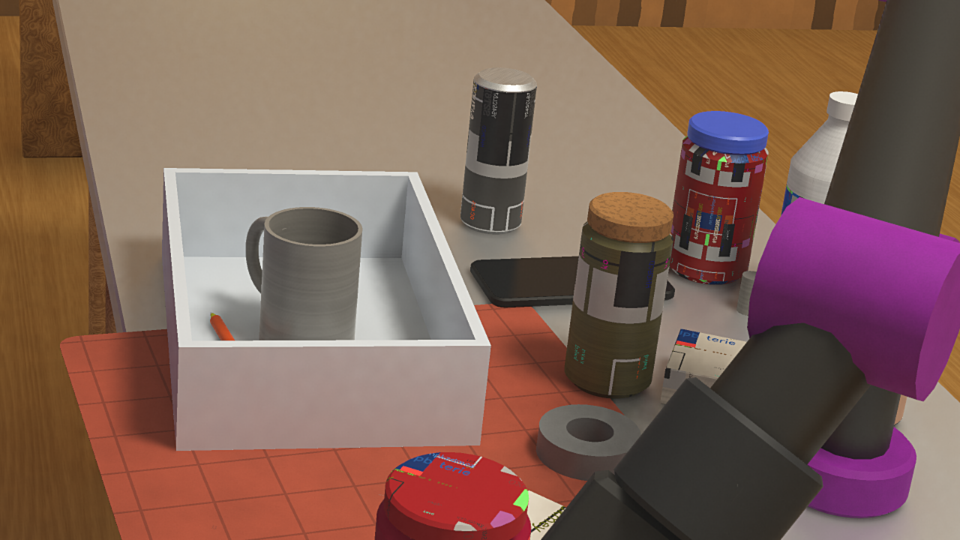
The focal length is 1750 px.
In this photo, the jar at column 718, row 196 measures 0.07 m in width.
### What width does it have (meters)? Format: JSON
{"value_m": 0.07}

